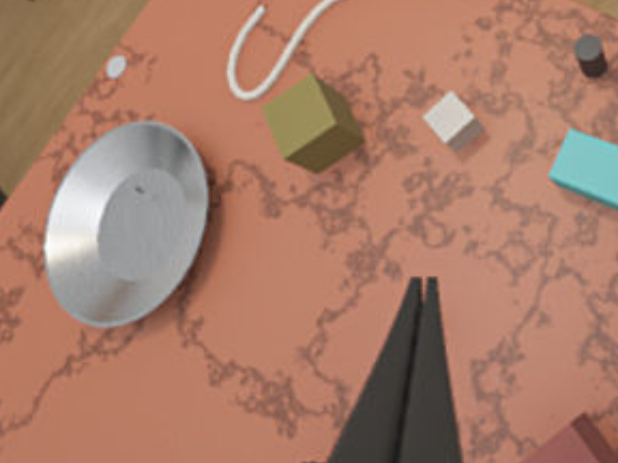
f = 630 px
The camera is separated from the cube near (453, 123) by 15.3 inches.
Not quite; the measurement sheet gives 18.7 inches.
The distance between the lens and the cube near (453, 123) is 18.7 inches.
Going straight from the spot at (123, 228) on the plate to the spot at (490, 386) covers 15.5 inches.
